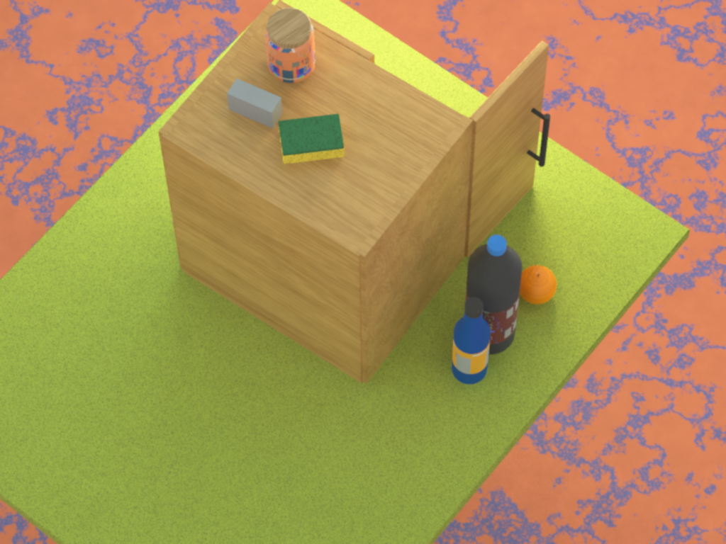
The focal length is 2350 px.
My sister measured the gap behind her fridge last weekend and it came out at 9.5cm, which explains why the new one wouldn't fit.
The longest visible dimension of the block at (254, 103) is 9cm.
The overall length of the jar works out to 12cm.
